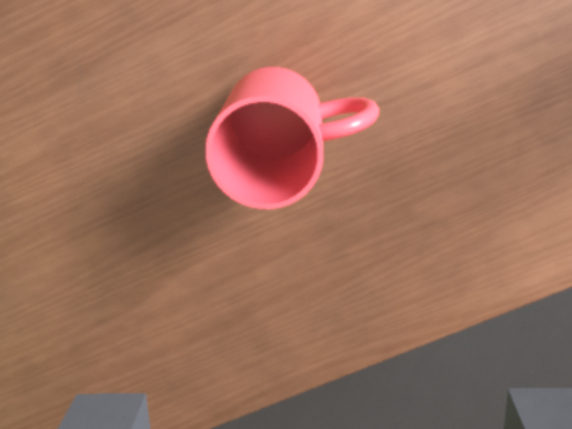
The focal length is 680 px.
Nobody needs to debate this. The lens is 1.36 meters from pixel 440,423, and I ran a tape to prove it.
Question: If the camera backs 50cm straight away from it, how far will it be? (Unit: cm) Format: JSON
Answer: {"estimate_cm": 186}

